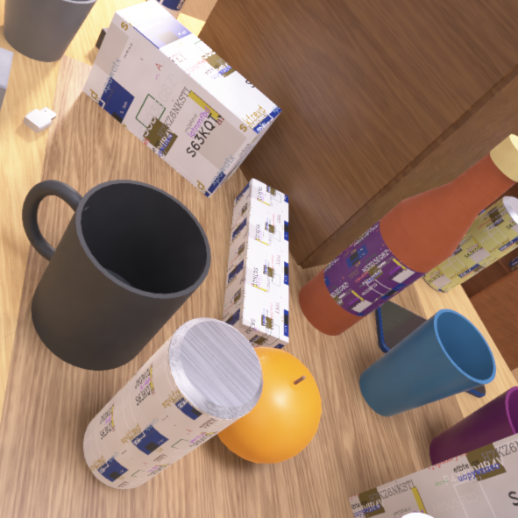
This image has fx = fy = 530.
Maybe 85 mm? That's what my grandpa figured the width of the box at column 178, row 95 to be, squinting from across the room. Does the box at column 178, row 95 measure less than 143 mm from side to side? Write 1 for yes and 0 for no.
1
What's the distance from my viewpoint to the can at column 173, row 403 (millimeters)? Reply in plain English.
In camera coordinates, the can at column 173, row 403 has a depth of 247 mm.
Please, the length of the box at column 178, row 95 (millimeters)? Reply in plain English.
The span of the box at column 178, row 95 along its longest direction is 171 mm.
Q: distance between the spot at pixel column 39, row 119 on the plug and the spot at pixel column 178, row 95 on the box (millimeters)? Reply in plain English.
The distance from the spot at pixel column 39, row 119 on the plug to the spot at pixel column 178, row 95 on the box is 126 mm.
